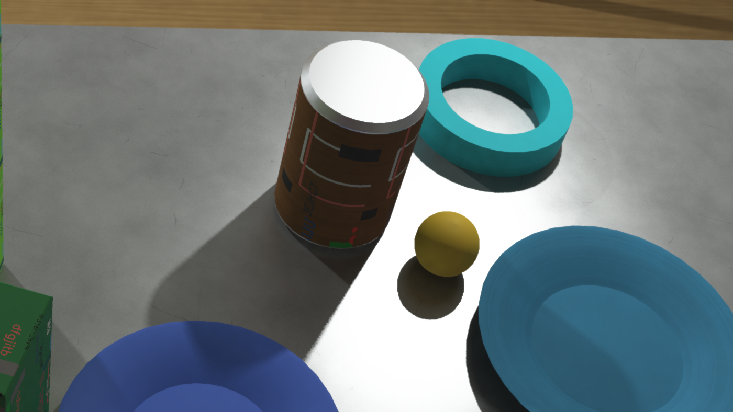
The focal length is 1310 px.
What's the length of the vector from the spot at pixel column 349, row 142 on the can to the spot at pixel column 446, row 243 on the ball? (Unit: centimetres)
9.3cm
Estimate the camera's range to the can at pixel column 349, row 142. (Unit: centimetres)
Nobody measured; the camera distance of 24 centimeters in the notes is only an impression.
72.1cm
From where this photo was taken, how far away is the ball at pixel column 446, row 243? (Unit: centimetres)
76.9cm
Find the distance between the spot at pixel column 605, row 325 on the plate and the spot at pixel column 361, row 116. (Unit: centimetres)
20.6cm
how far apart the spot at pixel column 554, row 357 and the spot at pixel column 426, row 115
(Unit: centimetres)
18.8cm
